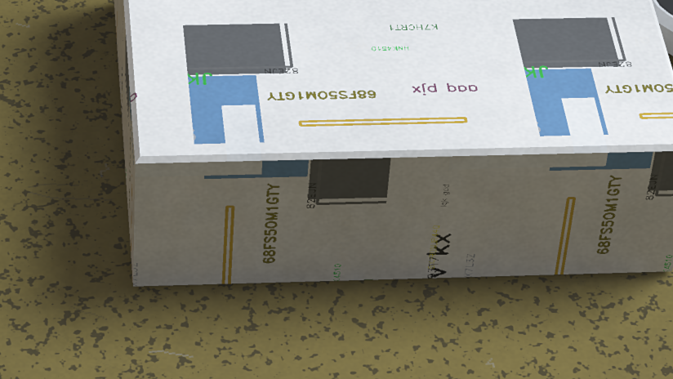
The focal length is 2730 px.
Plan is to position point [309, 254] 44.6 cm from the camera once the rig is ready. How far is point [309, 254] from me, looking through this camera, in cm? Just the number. 44.1
